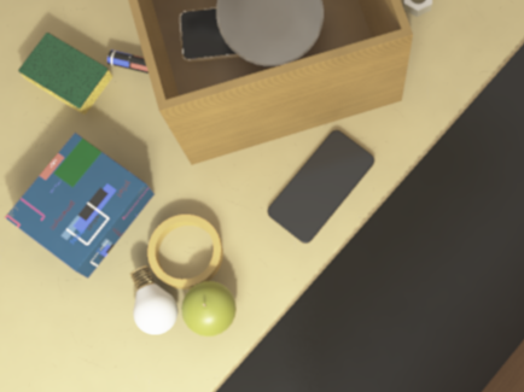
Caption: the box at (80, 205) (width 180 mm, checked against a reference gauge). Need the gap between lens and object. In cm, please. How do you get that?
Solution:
Physical size: about 18.0 cm (as stated)
Edges: (41, 174), (120, 236)
Size in pixels = sqrt((120 - 41)^2 + (236 - 174)^2) = 100 px
Focal length: about 900 px
Depth = focal length * physical size / size in pixels = 900 * 18.0 / 100 = 162.0 cm
